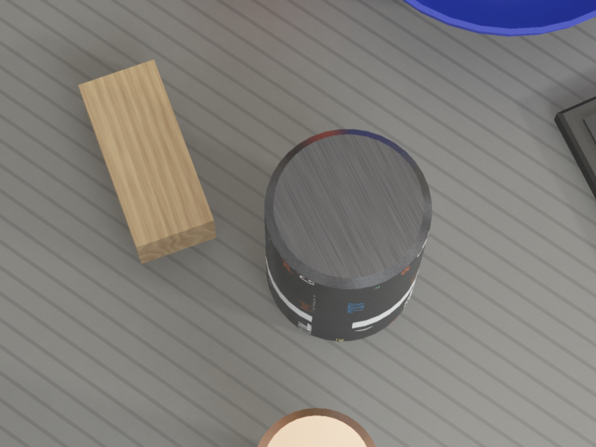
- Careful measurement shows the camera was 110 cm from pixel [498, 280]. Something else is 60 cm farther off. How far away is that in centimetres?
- 170 cm
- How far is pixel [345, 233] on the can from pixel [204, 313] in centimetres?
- Roughly 15.9 cm
